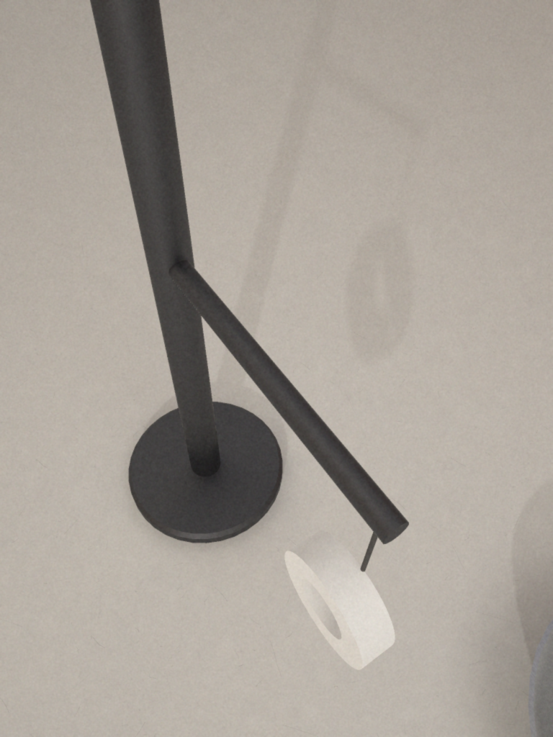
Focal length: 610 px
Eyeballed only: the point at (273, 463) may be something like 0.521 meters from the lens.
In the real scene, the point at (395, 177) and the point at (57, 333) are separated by 0.441 meters, point to point.
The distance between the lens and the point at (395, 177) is 0.744 meters.
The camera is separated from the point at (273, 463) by 0.488 meters.
